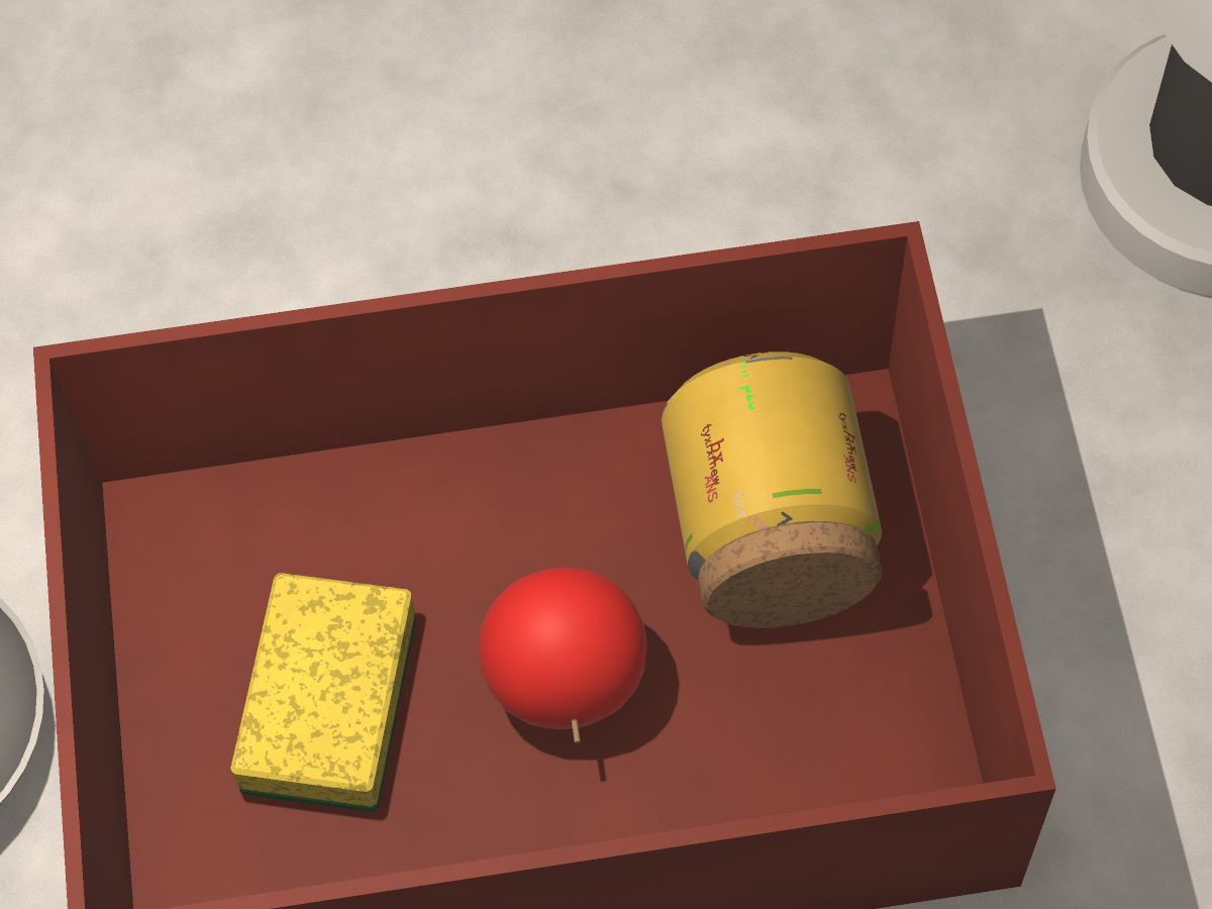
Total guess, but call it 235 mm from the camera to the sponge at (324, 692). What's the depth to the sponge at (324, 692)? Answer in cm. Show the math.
Real size ~ 6.4 cm
Edges: (252, 677), (398, 706)
Apparent size = sqrt((398 - 252)**2 + (706 - 677)**2) = 149 px
Focal length ~ 2690 px
Distance = focal length * real size / apparent size = 2690 * 6.4 / 149 = 115.5 cm
